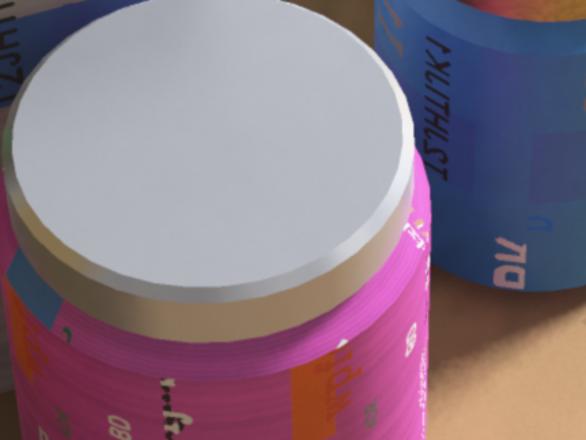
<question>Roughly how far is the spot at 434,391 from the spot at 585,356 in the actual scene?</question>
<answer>3.4 cm</answer>
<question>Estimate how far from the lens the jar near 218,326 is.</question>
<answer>56.2 cm</answer>
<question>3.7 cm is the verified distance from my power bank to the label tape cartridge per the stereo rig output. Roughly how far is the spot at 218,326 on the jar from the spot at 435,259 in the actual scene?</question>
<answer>15 cm</answer>
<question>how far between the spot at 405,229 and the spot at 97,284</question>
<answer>6 cm</answer>
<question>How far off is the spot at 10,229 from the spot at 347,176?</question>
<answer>6.4 cm</answer>
